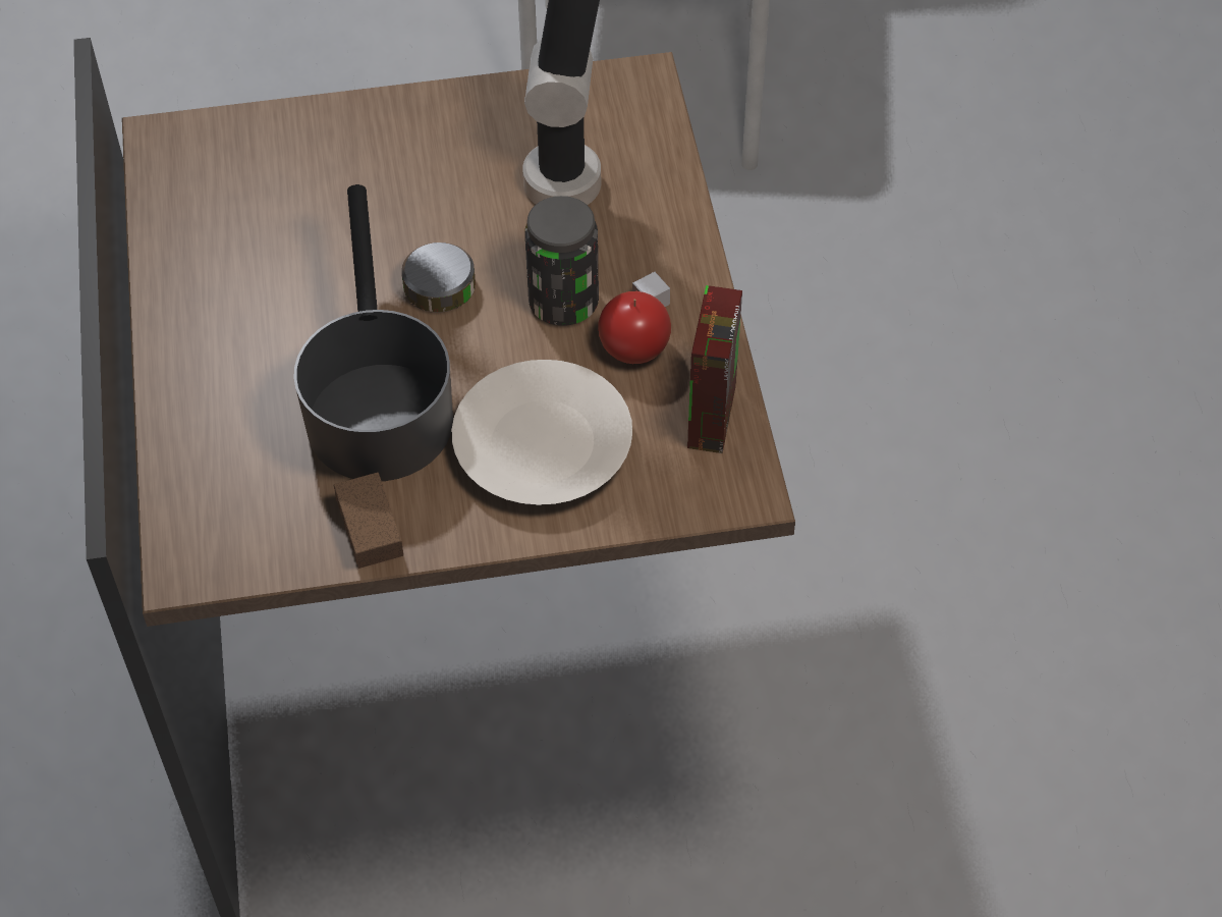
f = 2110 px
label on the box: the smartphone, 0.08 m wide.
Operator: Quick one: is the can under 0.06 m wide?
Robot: no
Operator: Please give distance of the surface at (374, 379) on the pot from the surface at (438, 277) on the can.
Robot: 0.15 m
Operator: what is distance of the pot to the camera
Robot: 2.41 m
